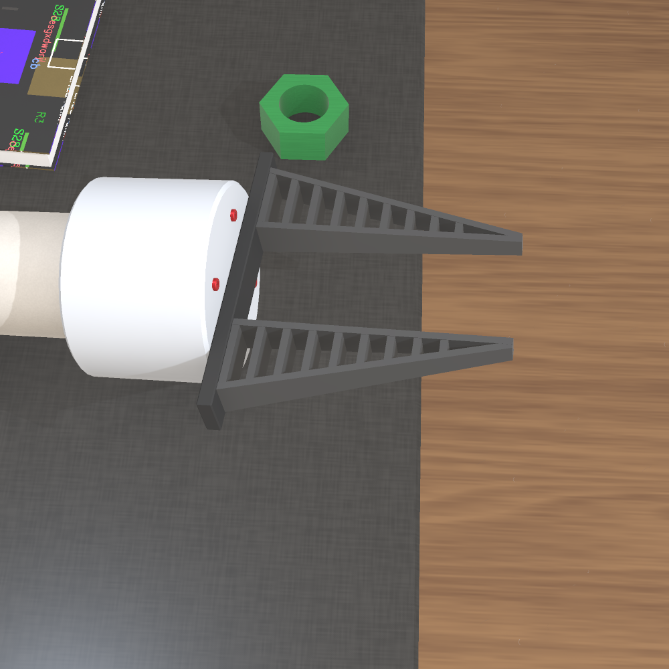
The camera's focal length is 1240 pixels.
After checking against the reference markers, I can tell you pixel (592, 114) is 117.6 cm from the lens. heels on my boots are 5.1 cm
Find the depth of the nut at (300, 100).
49.2 cm
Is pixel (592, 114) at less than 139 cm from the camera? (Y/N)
Y
